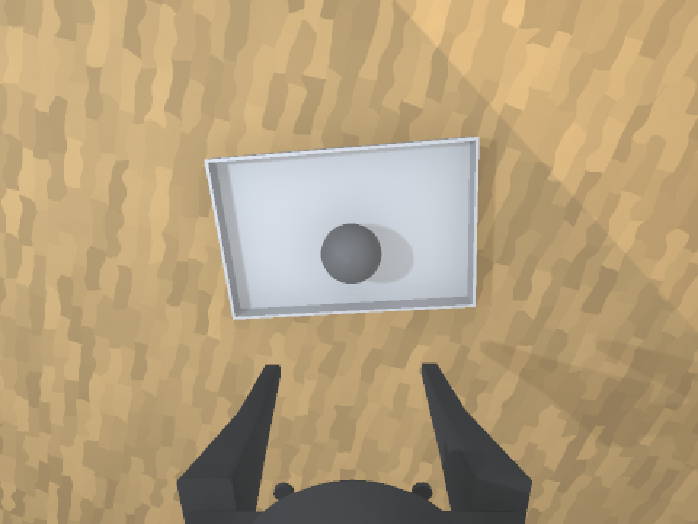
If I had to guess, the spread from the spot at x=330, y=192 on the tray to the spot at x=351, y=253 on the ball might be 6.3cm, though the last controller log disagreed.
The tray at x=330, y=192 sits 29.7cm from the camera.
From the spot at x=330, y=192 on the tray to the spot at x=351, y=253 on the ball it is 5.6cm.
